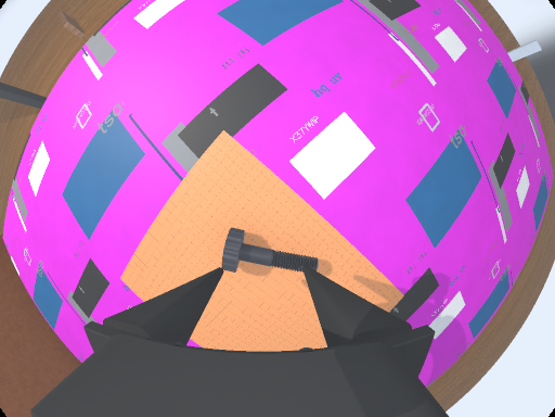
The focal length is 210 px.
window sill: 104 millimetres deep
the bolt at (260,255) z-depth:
219 millimetres
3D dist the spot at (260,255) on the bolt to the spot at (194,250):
92 millimetres
